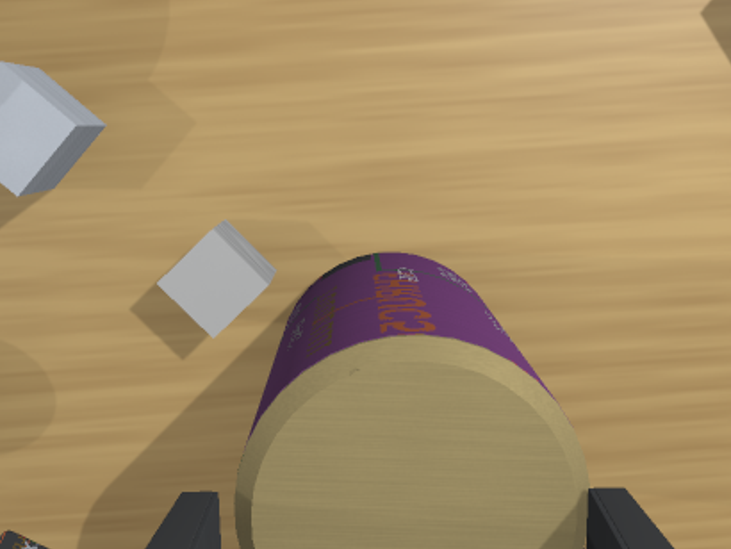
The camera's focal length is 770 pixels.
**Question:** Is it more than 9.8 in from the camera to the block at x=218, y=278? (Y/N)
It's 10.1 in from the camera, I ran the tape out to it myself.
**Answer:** Y

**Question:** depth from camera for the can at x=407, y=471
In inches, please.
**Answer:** It's 6.7 in away.

